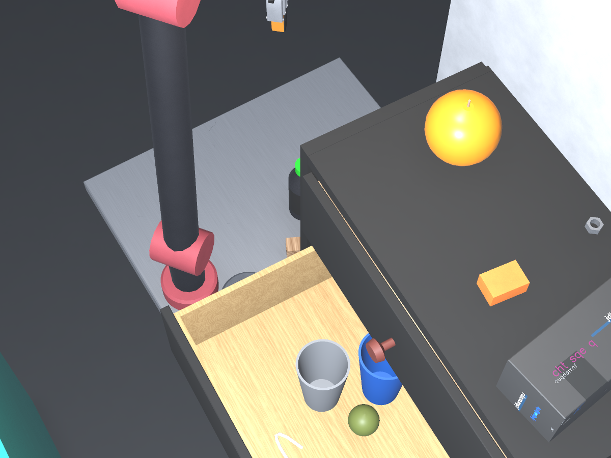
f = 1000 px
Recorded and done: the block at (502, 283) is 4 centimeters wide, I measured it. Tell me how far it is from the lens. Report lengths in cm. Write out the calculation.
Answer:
Actual size = 4.0 cm, as given
Opposite edges: (481, 291), (524, 274)
Apparent size = sqrt((524 - 481)^2 + (291 - 274)^2) = 46 px
Distance = focal length * actual size / apparent size = 1000 * 4.0 / 46 = 87.0 cm
